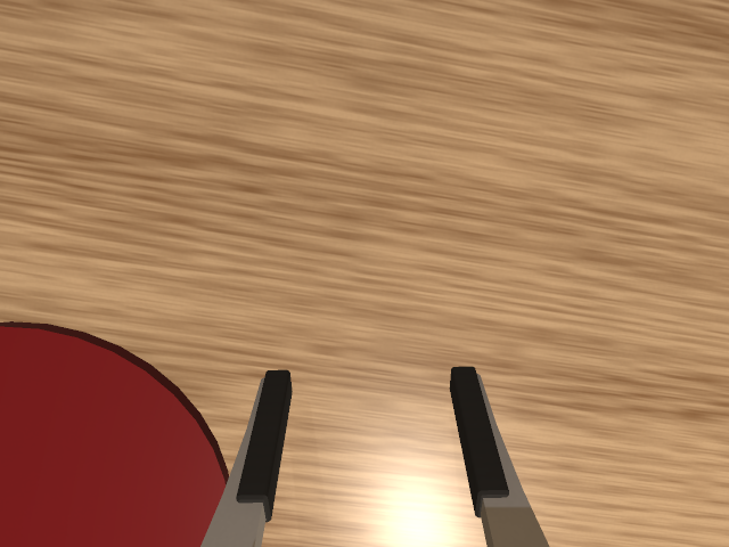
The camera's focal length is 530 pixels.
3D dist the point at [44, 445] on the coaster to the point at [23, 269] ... 4 centimetres
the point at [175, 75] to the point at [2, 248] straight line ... 6 centimetres
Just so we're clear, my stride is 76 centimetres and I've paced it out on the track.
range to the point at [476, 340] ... 13 centimetres
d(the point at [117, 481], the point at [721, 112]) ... 17 centimetres
